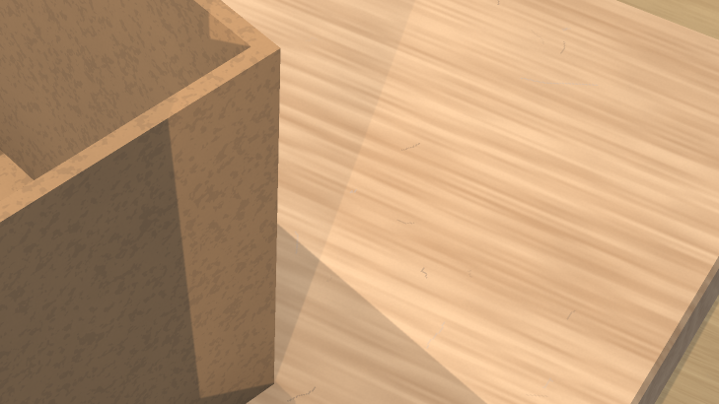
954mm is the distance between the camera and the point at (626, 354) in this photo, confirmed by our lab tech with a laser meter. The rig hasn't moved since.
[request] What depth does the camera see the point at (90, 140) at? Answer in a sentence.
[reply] It's 935mm away.
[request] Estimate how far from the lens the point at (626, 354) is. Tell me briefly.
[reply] 954mm, going by the figure you gave.
